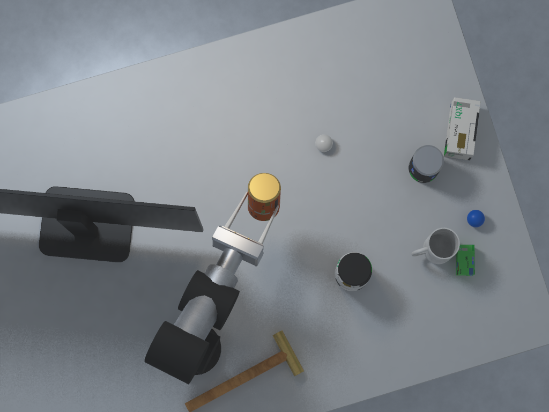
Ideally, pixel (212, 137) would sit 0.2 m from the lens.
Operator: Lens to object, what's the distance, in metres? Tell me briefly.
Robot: Estimated at 3.38 m.
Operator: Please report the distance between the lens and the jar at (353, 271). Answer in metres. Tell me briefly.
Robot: Depth: 3.2 m.
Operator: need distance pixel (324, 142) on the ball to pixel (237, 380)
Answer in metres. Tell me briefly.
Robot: Straight line: 0.6 m.
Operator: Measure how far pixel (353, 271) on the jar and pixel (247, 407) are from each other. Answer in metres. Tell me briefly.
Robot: The distance is about 0.42 m.
